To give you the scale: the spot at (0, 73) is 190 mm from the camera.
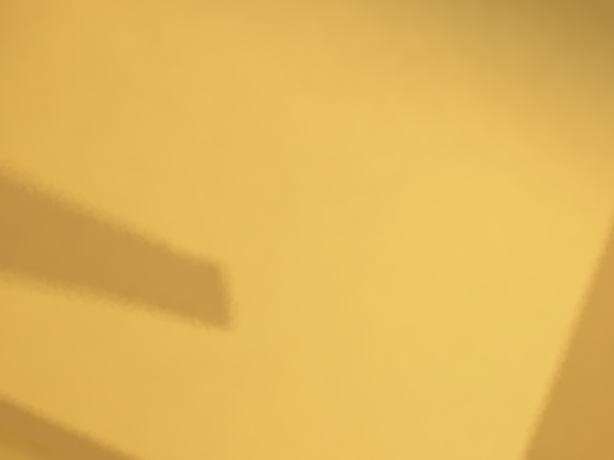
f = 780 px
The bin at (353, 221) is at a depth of 190 mm.
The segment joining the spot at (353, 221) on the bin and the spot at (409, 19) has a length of 57 mm.
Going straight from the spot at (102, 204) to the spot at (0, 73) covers 40 mm.
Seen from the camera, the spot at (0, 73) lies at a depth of 190 mm.
